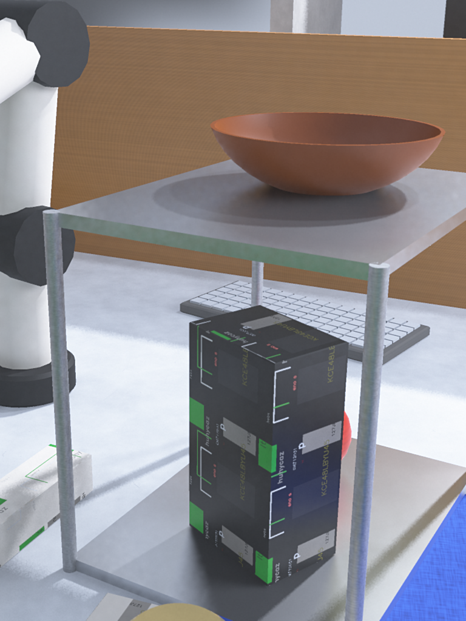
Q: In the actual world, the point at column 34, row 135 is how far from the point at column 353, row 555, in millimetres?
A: 529mm.
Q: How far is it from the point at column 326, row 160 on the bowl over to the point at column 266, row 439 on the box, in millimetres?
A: 189mm.
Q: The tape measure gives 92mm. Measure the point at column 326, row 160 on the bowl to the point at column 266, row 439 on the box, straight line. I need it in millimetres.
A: 92mm.
